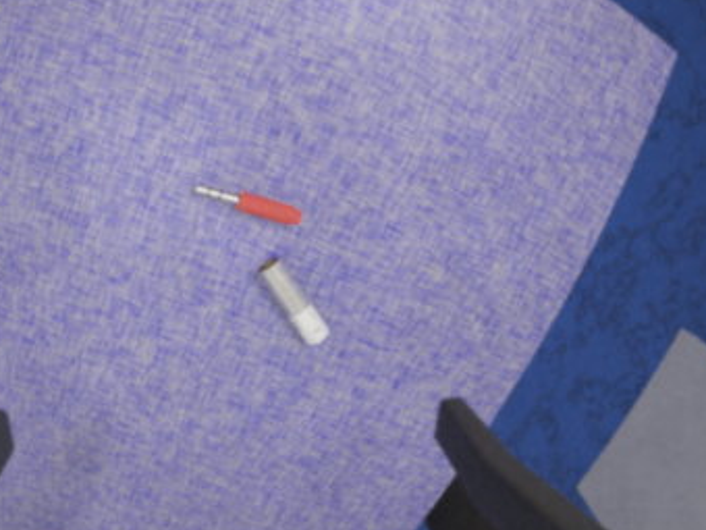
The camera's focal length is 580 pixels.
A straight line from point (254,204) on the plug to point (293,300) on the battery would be 7 centimeters long.
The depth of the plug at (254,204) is 36.9 centimeters.
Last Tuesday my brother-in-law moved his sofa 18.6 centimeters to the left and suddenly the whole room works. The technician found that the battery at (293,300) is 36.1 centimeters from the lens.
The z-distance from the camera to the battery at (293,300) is 36.1 centimeters.
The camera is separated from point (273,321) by 38.1 centimeters.
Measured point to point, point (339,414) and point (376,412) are 2.8 centimeters apart.
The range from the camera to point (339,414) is 41.4 centimeters.
